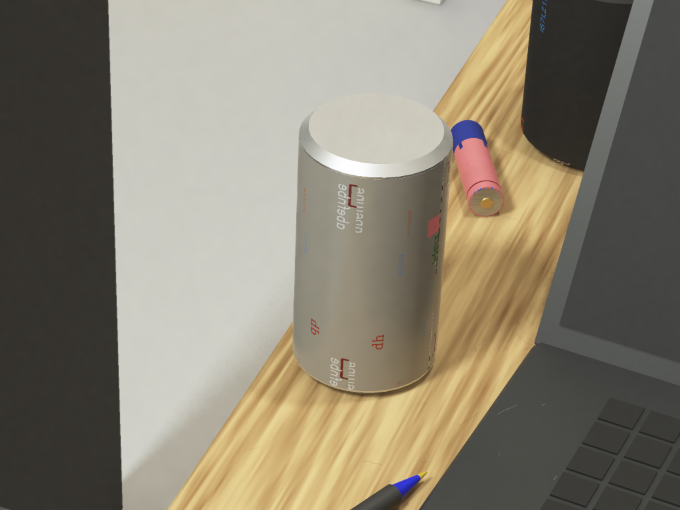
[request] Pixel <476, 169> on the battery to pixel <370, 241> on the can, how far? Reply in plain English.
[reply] Taking depth into account, pixel <476, 169> on the battery and pixel <370, 241> on the can are 19 cm apart.
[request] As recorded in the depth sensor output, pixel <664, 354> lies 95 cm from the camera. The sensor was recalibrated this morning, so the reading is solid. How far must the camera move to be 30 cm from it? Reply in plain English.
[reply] That would be 65 cm.
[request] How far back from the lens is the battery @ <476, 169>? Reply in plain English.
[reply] Relative to the camera, the battery @ <476, 169> sits at a depth of 107.8 cm.
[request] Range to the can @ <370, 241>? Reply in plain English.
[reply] Measured from the camera, the can @ <370, 241> is 90.1 cm away.
